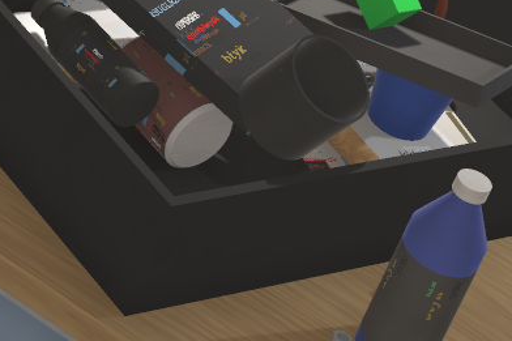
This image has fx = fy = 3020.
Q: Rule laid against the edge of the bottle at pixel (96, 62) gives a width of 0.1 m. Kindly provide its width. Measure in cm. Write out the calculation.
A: Physical span ≈ 10.0 cm (your figure)
Answer: 10.0 cm
